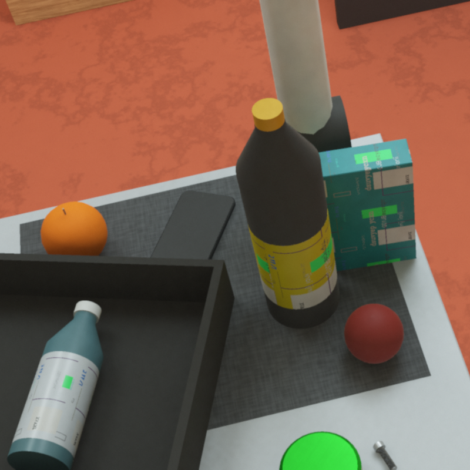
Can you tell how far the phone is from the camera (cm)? 127.2 centimetres
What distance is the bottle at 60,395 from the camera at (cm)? 106 centimetres
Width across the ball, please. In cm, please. 6.5 centimetres
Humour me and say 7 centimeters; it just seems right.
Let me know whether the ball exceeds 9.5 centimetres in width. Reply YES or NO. NO
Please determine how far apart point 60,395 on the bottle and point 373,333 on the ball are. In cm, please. 34.3 centimetres
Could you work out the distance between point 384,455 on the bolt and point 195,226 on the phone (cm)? 40.5 centimetres
